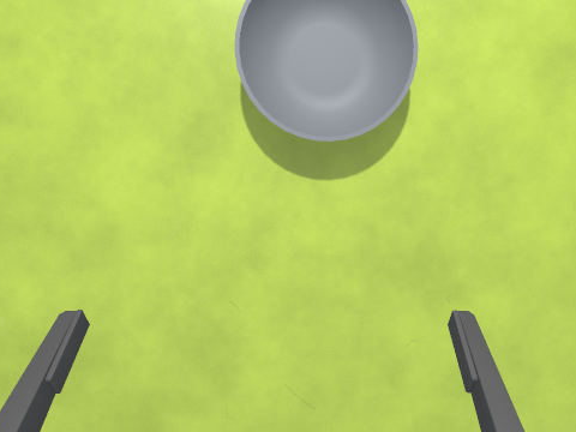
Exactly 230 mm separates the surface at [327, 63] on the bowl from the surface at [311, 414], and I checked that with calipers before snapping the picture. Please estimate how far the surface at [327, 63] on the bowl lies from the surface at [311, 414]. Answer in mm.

The stated value is 230 mm.

